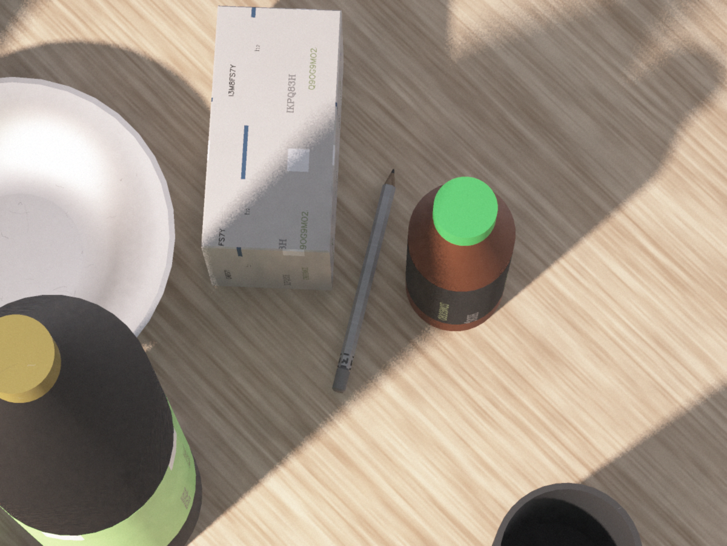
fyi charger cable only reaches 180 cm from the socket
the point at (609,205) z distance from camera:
108.4 cm
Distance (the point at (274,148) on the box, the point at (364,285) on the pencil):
9.6 cm
